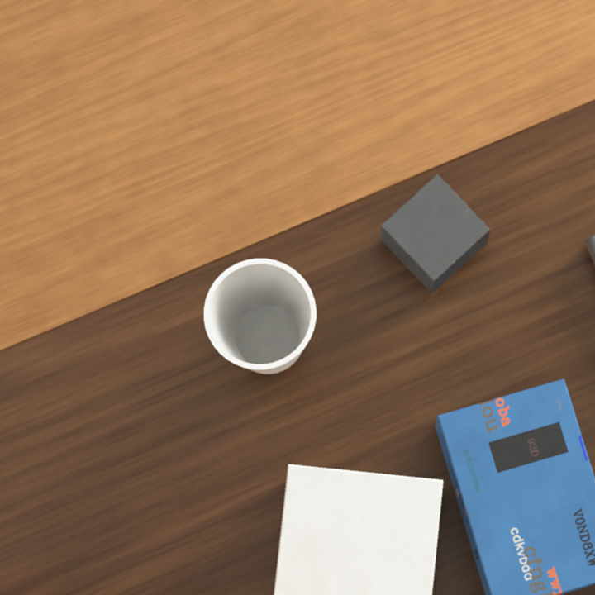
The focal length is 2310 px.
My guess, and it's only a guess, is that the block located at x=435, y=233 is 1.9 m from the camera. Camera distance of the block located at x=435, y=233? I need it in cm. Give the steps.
Real size ≈ 5.4 cm
Edge pixels: (403, 262), (465, 204)
Apparent size = √((465 − 403)² + (262 − 204)²) = 85 px
Distance = focal length × real size ÷ apparent size = 2310 × 5.4 ÷ 85 = 146.8 cm
